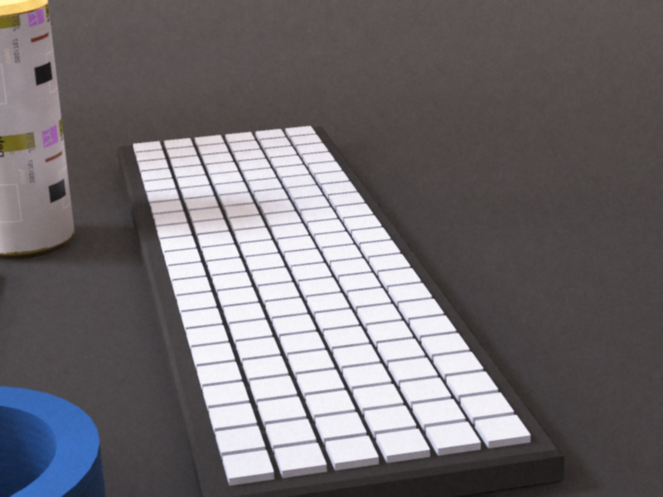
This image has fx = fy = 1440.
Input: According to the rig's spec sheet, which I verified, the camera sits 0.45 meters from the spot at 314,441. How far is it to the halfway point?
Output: 0.225 meters
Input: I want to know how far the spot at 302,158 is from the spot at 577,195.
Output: About 0.138 meters
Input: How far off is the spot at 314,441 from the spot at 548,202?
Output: About 0.271 meters
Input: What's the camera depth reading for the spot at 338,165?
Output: About 0.713 meters
